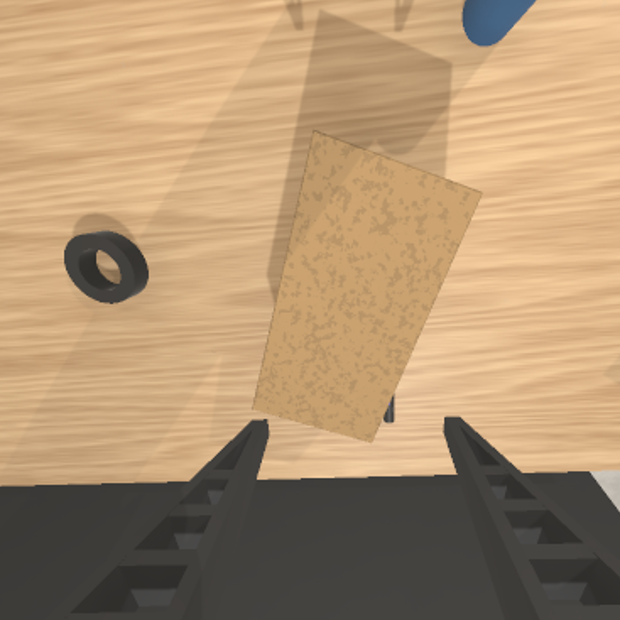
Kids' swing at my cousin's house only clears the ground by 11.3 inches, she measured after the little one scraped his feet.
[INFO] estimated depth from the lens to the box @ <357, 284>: 7.2 inches
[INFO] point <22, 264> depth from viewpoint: 13.1 inches
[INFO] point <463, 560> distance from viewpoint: 19.3 inches
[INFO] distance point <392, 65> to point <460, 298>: 6.4 inches
